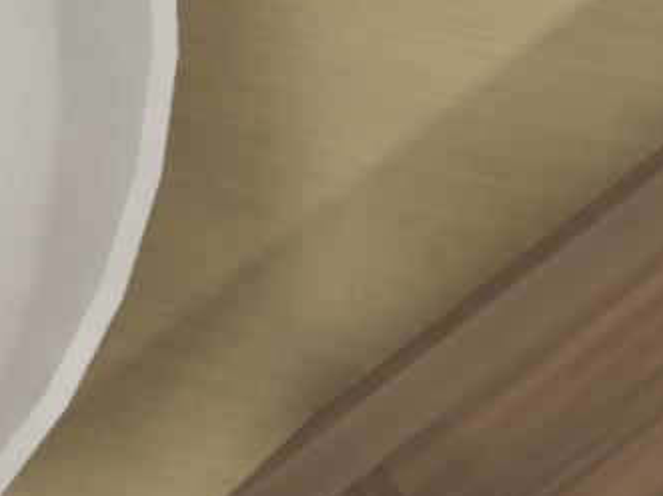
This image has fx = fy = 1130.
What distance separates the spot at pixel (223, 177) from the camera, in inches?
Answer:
7.2 inches.
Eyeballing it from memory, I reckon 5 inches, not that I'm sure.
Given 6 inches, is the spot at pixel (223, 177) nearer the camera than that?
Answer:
Nope.
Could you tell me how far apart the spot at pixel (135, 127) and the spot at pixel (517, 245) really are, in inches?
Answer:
2.5 inches.
